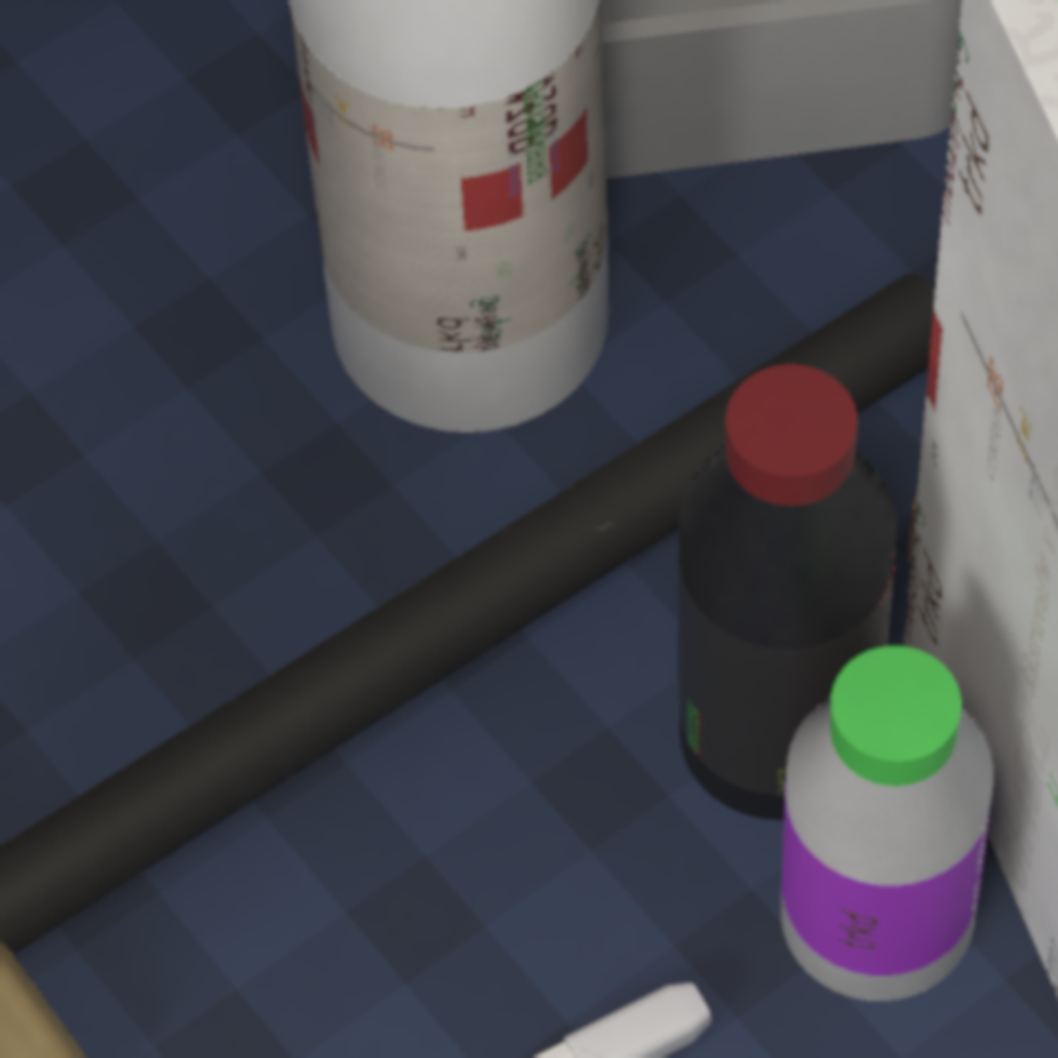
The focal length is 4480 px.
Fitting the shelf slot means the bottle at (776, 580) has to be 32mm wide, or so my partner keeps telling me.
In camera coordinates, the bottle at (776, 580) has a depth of 1049mm.
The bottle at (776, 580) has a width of 50mm.
